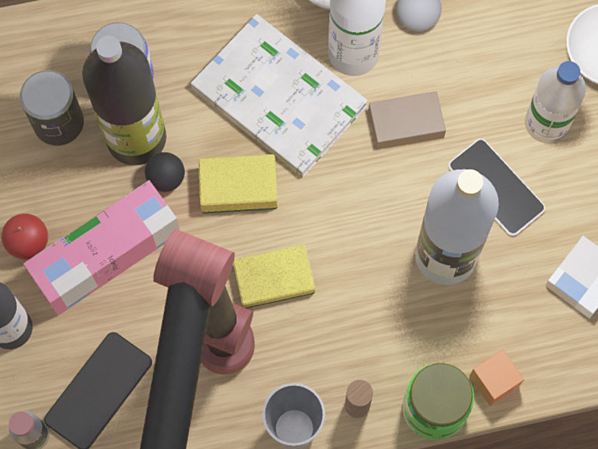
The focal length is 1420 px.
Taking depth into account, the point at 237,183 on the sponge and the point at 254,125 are 0.1 m apart.
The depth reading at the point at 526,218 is 2.01 m.
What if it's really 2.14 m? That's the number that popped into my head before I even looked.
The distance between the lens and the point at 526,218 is 2.01 m.
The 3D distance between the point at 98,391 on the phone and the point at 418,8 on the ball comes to 0.71 m.
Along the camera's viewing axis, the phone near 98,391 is 1.94 m out.
